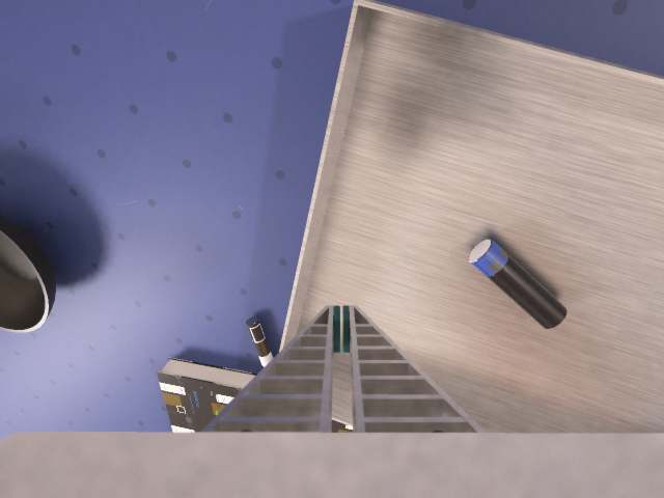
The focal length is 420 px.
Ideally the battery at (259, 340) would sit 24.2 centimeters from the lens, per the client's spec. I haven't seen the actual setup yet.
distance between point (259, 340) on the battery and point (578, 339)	22.6 centimeters.
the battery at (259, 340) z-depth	33.7 centimeters.
